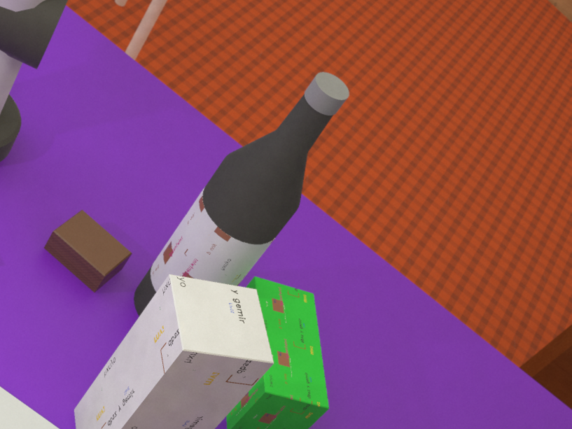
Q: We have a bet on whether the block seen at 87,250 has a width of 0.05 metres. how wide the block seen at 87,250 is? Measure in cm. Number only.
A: 6.9
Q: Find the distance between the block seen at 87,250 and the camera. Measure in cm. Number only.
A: 99.1
